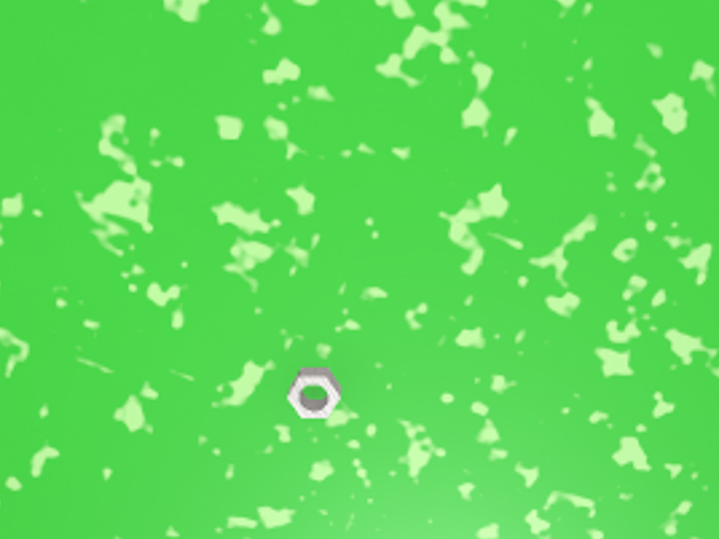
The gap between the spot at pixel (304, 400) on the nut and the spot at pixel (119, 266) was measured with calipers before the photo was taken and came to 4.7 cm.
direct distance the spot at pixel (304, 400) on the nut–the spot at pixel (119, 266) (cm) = 4.7
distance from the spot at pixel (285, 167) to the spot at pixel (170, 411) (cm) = 6
